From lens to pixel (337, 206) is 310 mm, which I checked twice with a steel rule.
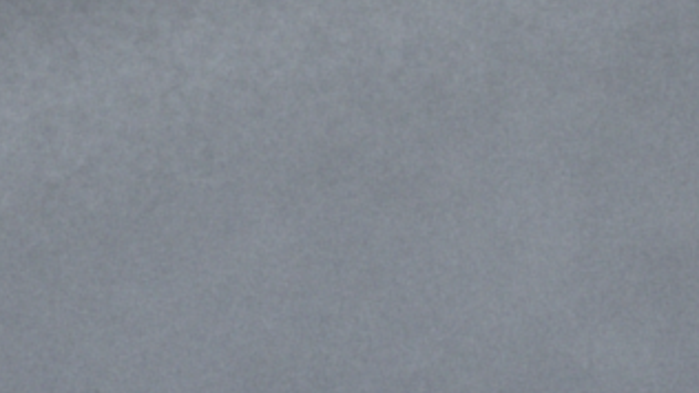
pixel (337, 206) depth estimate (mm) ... 310
